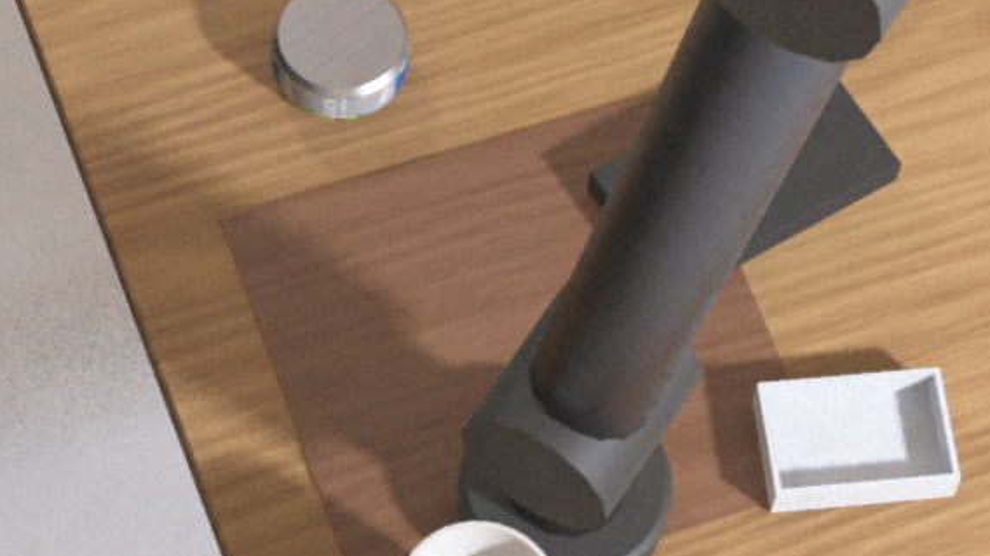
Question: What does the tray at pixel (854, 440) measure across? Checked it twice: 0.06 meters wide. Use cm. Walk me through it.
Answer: True size = 6.0 cm, as given
There's nothing to calculate: the width is 6.0 cm.
